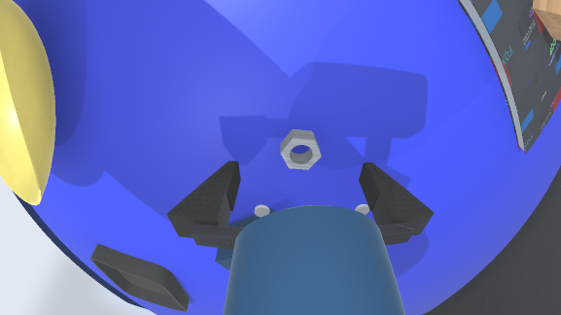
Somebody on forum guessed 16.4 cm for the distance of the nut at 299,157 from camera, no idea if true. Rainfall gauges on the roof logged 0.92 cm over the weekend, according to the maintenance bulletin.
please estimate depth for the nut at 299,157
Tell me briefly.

Approximately 12.1 cm.

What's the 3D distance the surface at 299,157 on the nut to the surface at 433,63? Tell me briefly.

roughly 9.6 cm

